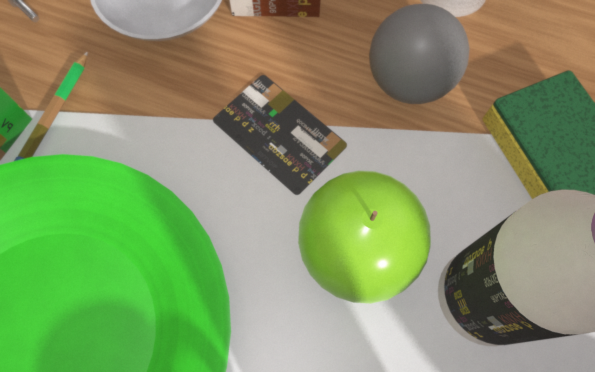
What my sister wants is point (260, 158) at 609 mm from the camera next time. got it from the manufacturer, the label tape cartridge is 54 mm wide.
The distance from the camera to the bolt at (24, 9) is 395 mm.
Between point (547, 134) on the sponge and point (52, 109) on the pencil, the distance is 342 mm.
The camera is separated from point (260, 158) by 358 mm.
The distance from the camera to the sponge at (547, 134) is 336 mm.
